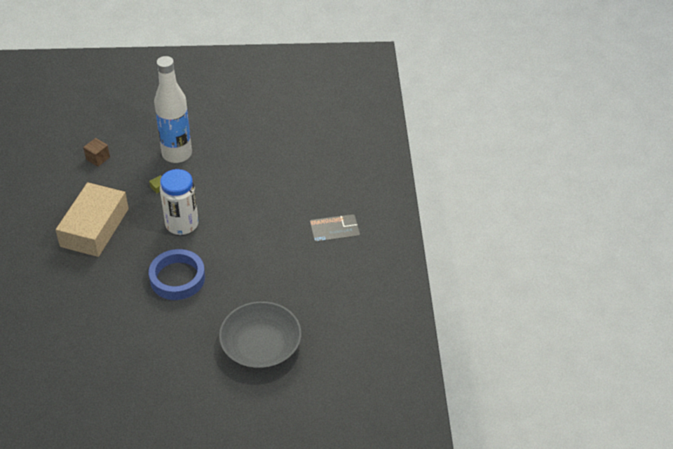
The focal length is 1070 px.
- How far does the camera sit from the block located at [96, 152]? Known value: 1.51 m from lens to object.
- 1.51 m
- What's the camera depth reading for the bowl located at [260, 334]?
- 1.33 m
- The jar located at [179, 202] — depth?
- 1.39 m
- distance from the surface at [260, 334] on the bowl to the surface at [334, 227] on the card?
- 0.2 m
